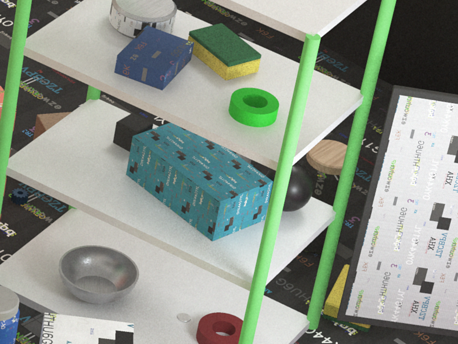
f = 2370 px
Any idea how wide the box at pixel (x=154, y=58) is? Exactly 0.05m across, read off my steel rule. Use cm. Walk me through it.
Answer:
Actual size = 5.0 cm (as stated)
There's nothing to calculate: the width is 5.0 cm.
